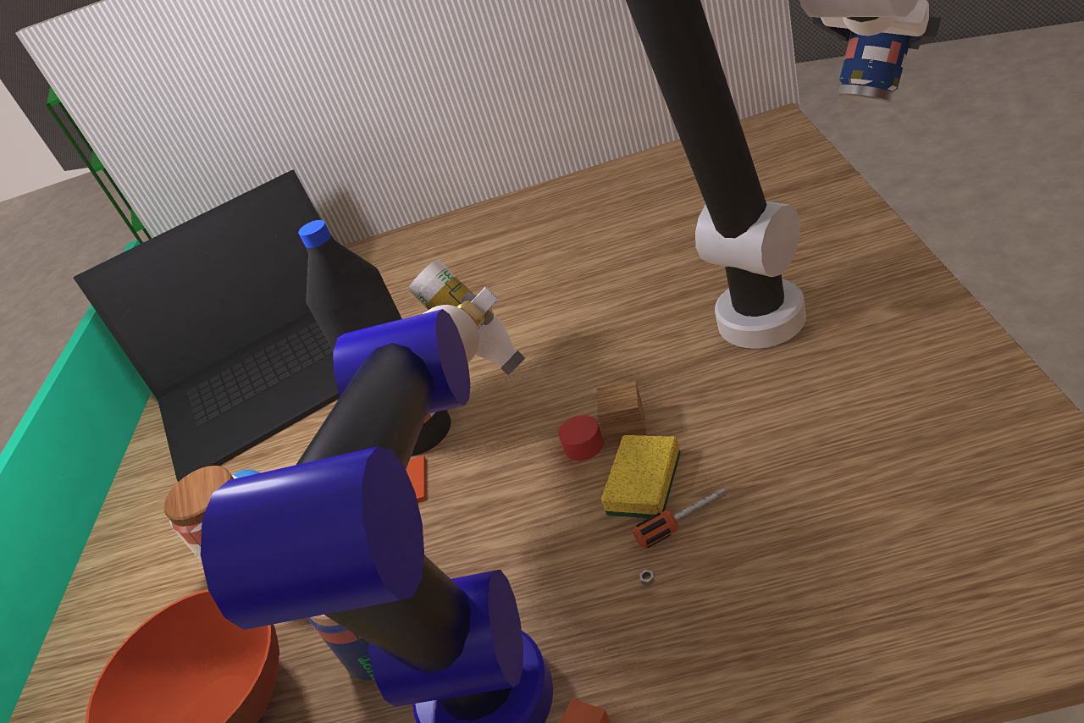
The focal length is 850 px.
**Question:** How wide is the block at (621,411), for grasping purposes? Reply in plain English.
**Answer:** The span of the block at (621,411) from edge to edge is 51 mm.

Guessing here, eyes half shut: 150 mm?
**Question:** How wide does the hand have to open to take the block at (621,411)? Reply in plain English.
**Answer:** The span of the block at (621,411) from edge to edge is 51 mm.

